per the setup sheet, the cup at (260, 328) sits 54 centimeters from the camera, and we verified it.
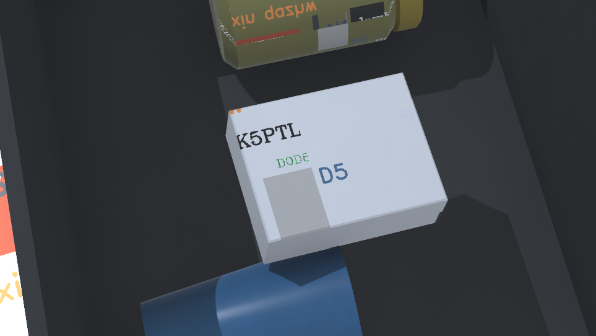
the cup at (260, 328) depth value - 54 centimeters
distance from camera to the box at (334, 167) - 54 centimeters
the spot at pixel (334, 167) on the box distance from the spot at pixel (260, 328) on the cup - 6 centimeters
